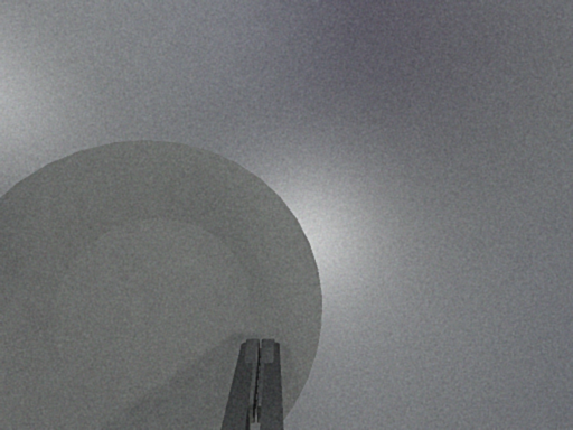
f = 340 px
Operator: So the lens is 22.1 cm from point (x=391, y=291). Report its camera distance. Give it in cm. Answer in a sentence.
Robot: The z-distance from the camera to point (x=391, y=291) is 22.1 cm.
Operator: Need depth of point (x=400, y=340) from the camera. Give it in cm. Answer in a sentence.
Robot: The depth at point (x=400, y=340) is 22.1 cm.
